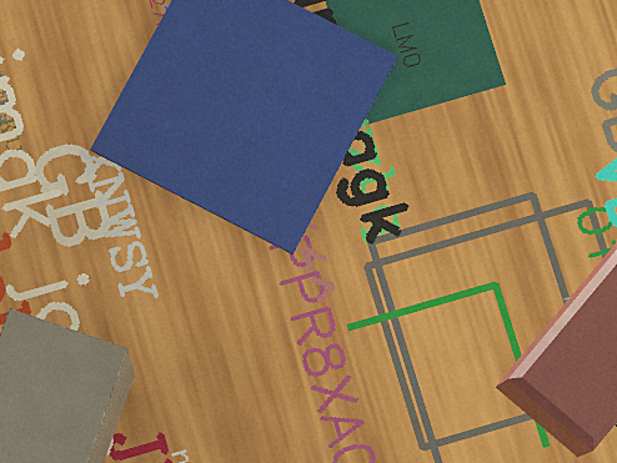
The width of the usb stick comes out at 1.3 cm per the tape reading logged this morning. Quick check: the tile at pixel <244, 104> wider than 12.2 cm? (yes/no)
no
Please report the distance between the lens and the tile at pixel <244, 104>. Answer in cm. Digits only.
109.5
